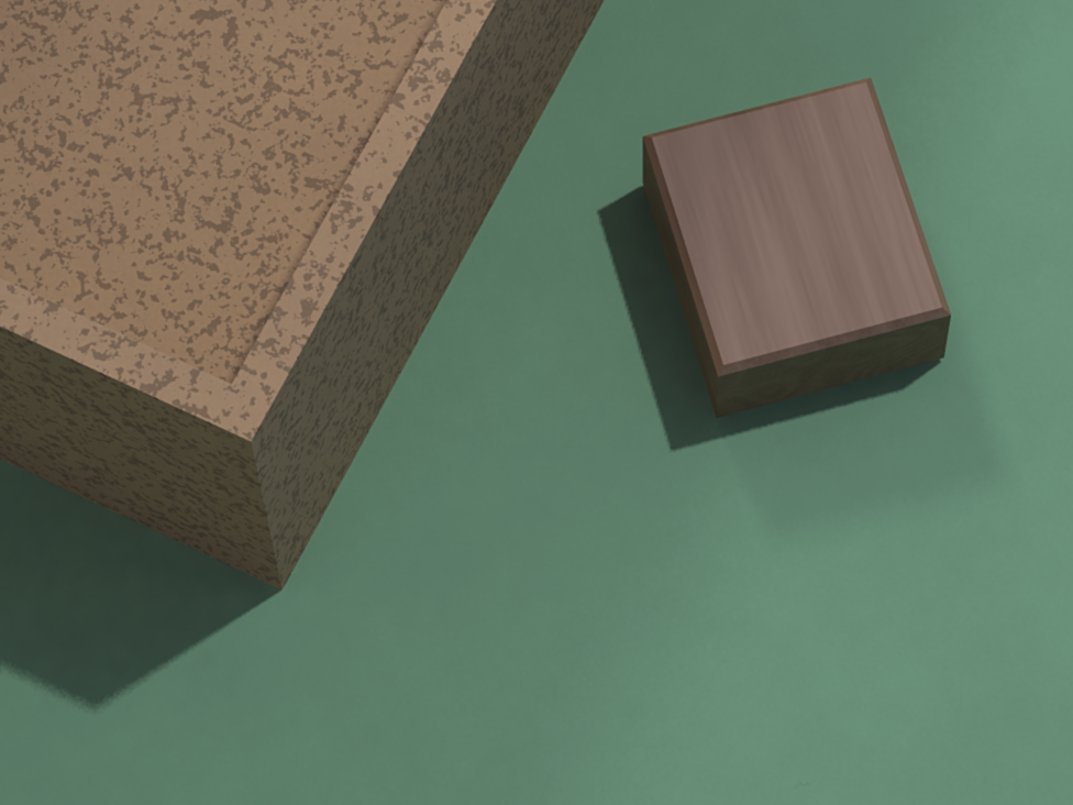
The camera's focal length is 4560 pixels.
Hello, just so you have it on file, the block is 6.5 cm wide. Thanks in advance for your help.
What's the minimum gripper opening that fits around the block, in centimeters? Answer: 6.5 cm, as you mentioned.
